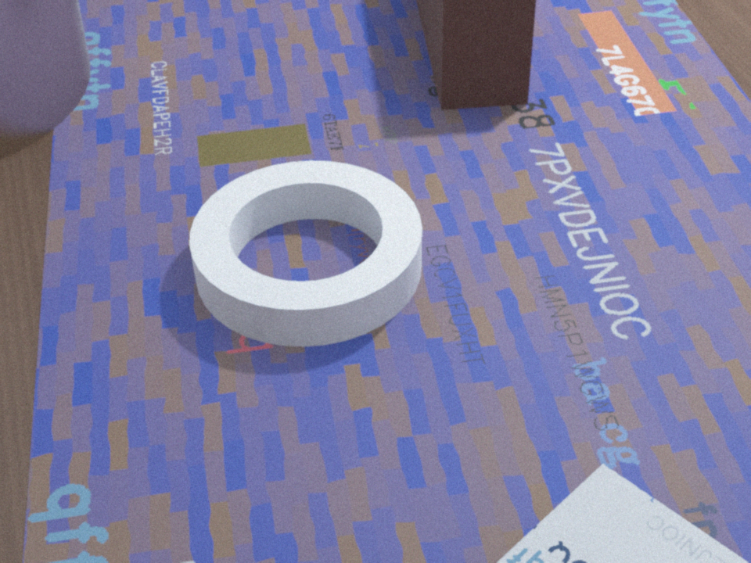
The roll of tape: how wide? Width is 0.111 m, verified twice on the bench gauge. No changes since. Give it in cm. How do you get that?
True size = 11.1 cm, as given
So the width is 11.1 cm.
